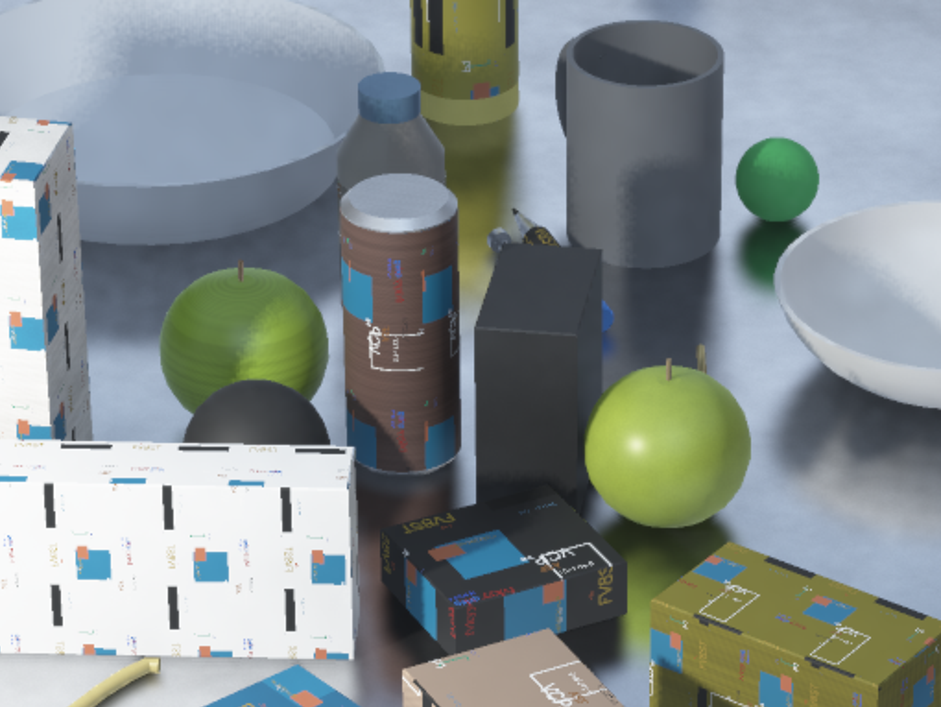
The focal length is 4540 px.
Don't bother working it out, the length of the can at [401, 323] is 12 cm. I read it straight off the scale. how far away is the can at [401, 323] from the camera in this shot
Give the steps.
Real span ≈ 12.0 cm, as given
Edges: (397, 174), (406, 474)
Span in the image = sqrt((406 - 397)^2 + (474 - 174)^2) = 300 px
Distance from the camera = focal length * real span / span in the image = 4540 * 12.0 / 300 = 181.6 cm
